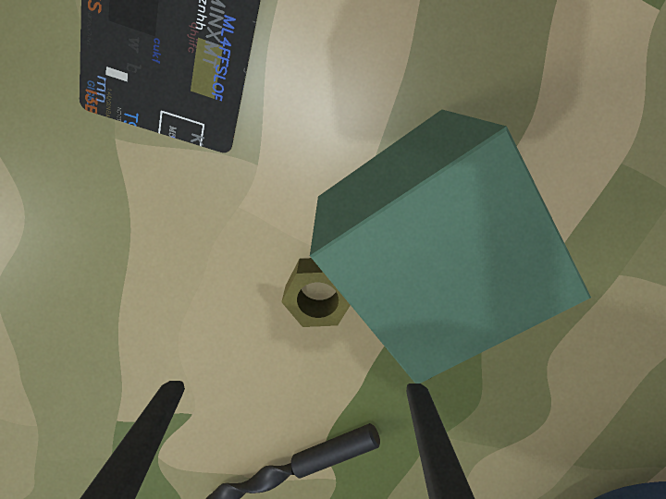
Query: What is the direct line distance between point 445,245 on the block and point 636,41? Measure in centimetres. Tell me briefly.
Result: The straight-line distance between point 445,245 on the block and point 636,41 is 10.3 cm.
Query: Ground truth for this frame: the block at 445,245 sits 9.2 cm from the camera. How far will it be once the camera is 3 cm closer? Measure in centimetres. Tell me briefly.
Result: That comes to 6.2 cm.
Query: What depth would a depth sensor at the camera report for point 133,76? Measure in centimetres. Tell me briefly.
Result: In camera coordinates, point 133,76 has a depth of 12.5 cm.
